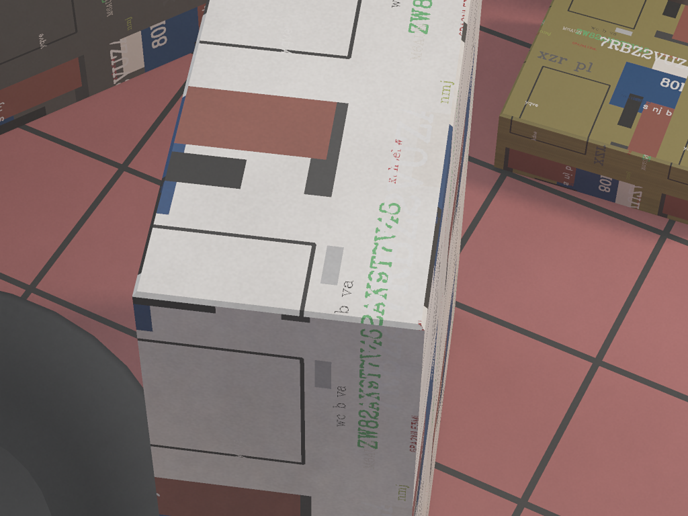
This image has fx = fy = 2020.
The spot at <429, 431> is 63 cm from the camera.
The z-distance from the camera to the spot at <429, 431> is 63 cm.
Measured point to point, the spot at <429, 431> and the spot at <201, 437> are 12.2 cm apart.
